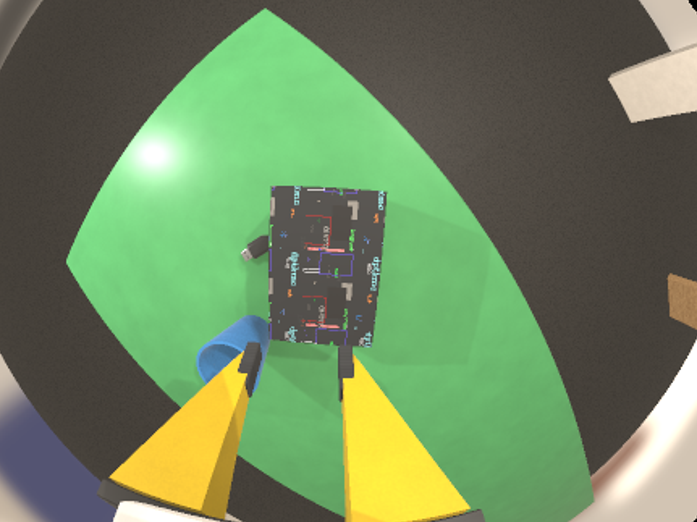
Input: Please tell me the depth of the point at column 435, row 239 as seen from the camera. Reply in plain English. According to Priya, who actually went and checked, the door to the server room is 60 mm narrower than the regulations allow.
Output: Somewhere near 301 mm.
